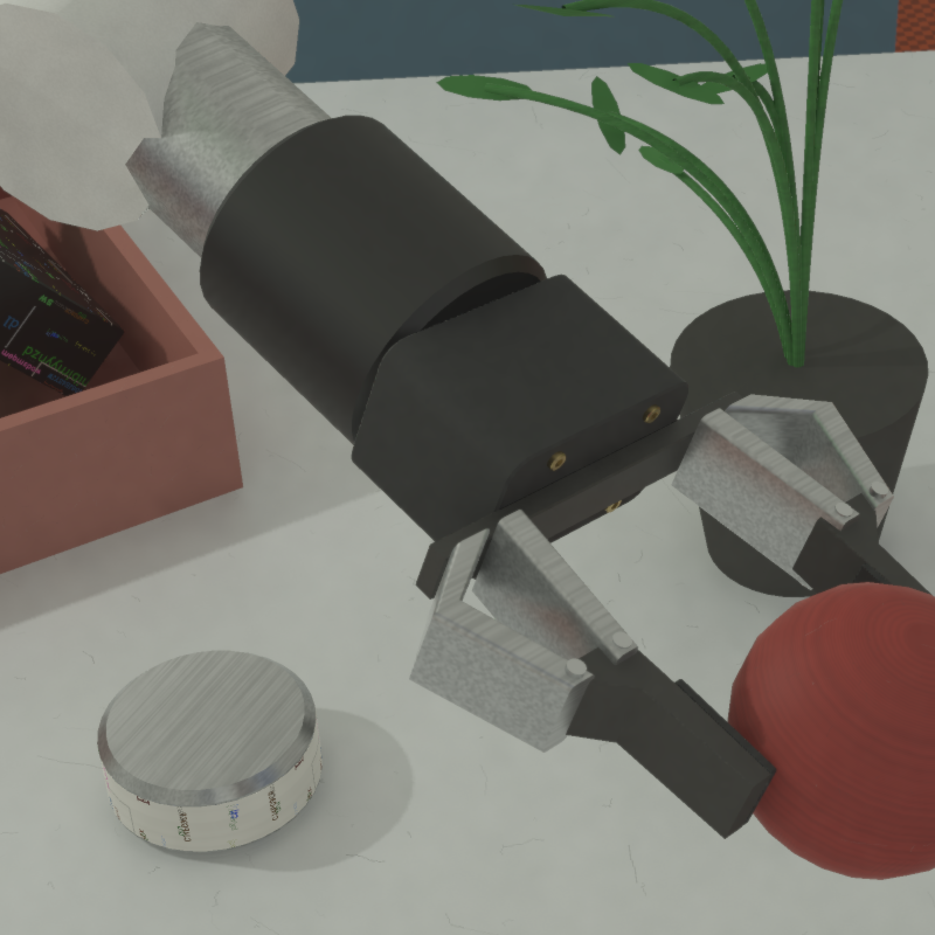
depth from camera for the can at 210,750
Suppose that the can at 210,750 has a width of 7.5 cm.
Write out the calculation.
True span ≈ 7.5 cm (as stated)
Edges: (102, 773), (318, 730)
Span in pixels = sqrt((318 - 102)^2 + (773 - 730)^2) = 220 px
Focal length ≈ 2330 px
Depth = focal length * true span / span in pixels = 2330 * 7.5 / 220 = 79.4 cm
